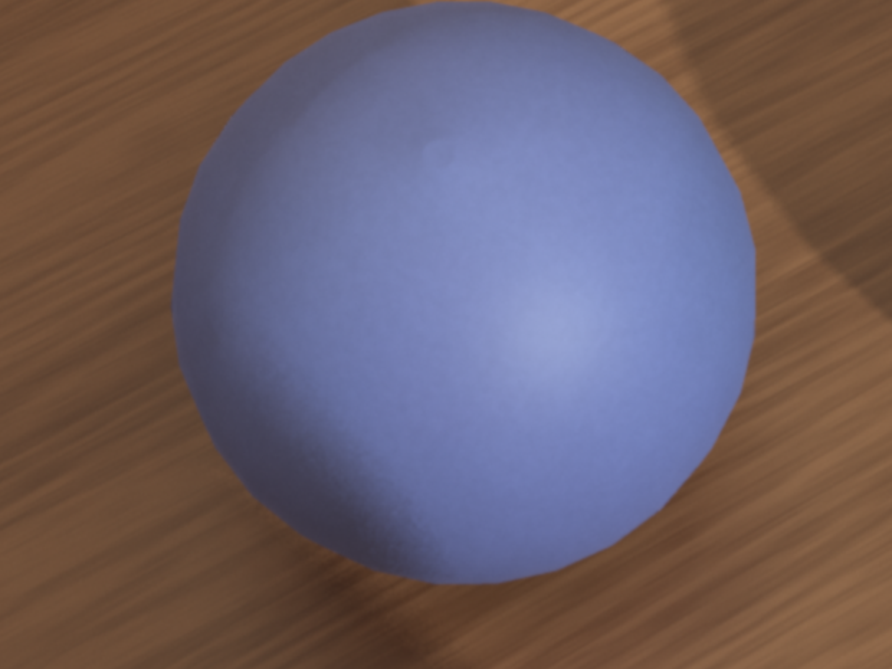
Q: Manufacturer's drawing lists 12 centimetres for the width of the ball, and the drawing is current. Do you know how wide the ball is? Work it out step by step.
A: True span = 12.0 cm (your figure)
No estimate is needed, so the answer is 12.0 cm.
